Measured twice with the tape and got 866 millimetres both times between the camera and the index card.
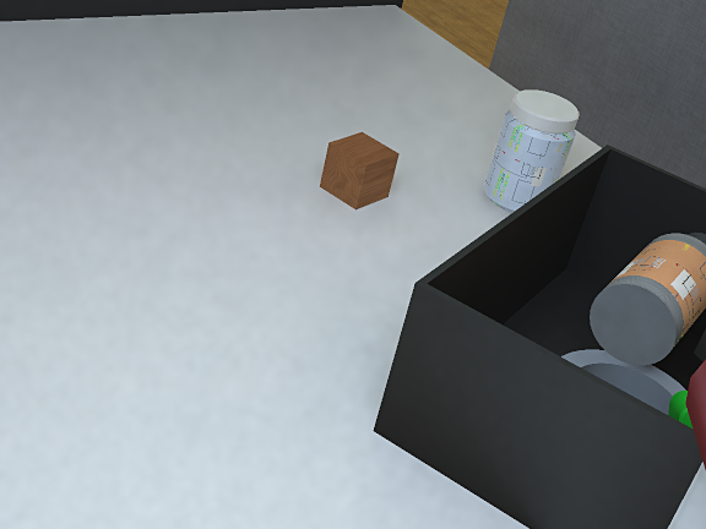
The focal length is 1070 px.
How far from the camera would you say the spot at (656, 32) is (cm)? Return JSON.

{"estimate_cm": 133.7}

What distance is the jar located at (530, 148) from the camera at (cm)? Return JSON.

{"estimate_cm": 94.5}

